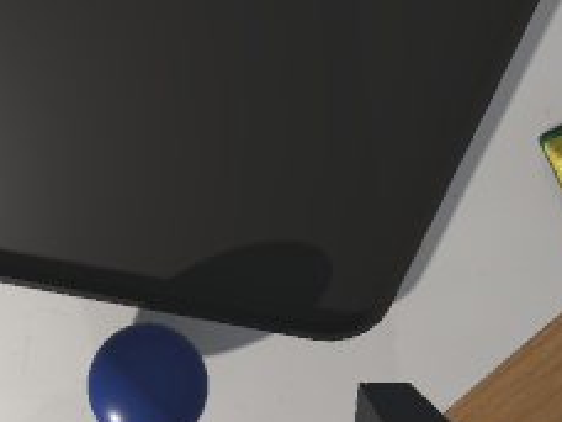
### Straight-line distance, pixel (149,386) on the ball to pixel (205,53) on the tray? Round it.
About 7 inches.

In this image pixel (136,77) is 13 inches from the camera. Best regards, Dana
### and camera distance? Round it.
13 inches.

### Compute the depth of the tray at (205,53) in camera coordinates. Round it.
About 13 inches.

